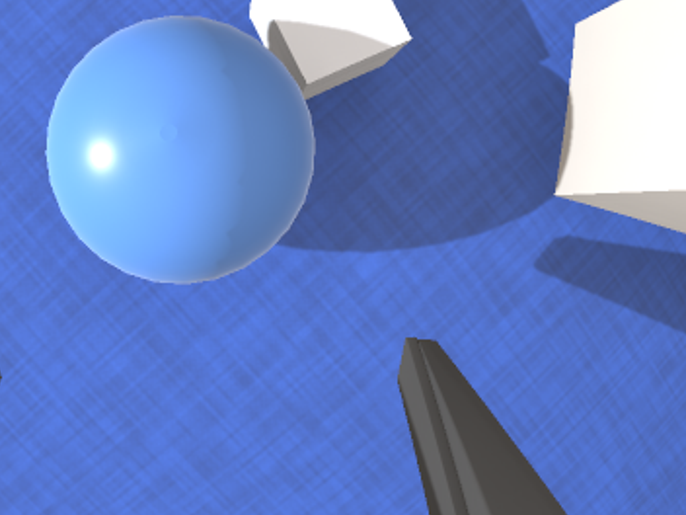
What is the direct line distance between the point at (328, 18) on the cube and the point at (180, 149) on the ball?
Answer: approximately 6.3 cm
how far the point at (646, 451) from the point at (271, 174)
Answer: approximately 18.8 cm
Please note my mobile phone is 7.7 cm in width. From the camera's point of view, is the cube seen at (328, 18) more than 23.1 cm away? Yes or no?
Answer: no
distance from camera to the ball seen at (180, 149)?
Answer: approximately 12 cm
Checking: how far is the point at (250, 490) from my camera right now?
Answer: approximately 19.6 cm
